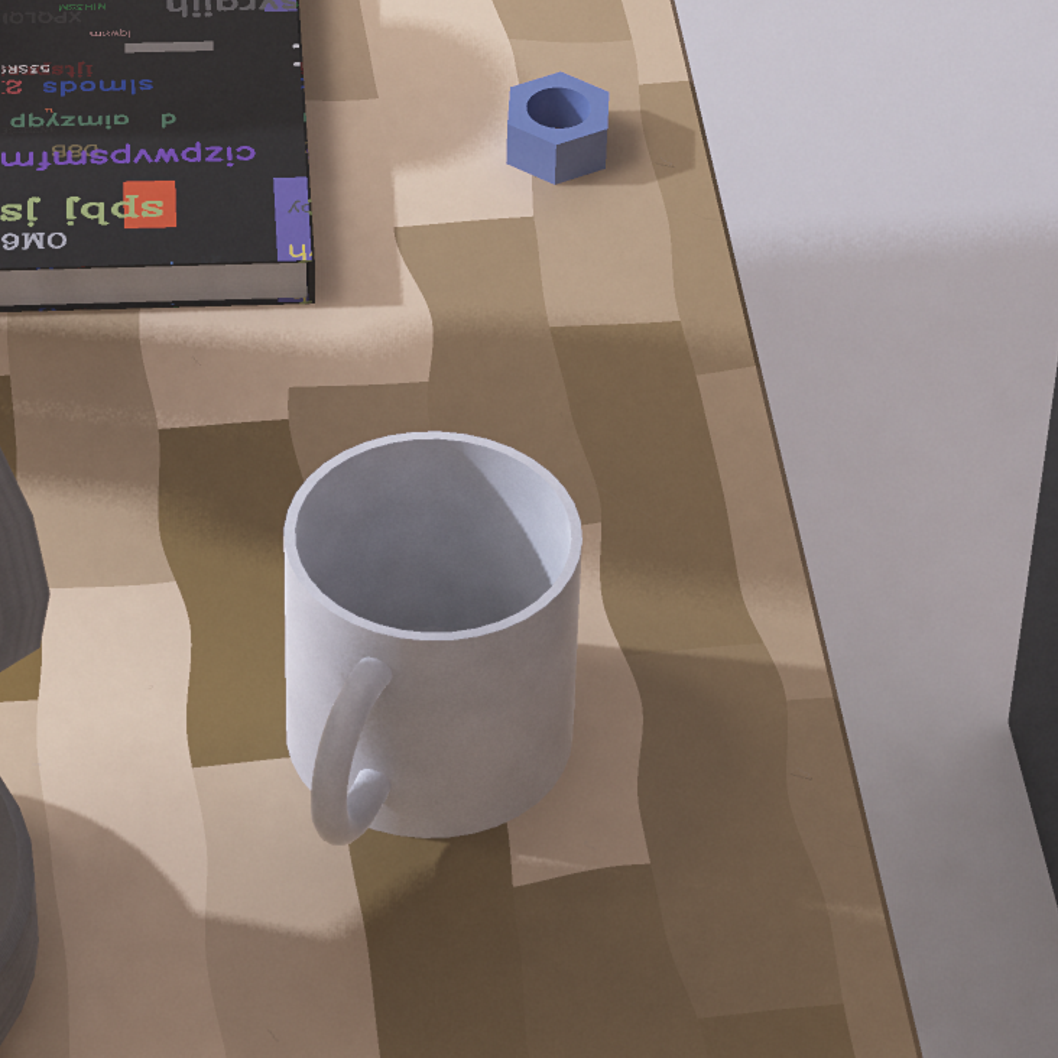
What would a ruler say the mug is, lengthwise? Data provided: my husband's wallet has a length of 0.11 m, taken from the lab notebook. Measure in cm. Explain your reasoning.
Distance from the camera ≈ 136.6 cm
Endpoints: (433, 432), (433, 837)
Size in the image = 837 − 432 = 405 px
Focal length ≈ 4890 px
Physical size = distance from the camera × size in the image / focal length = 136.6 × 405 / 4890 = 11.3 cm
